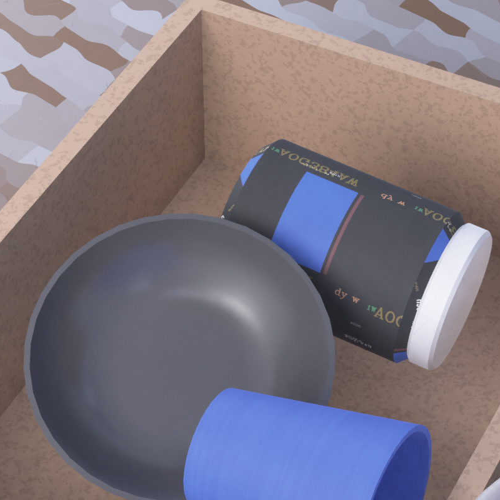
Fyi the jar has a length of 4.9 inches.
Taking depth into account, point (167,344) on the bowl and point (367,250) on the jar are 3.9 inches apart.
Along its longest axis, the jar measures 4.9 inches.
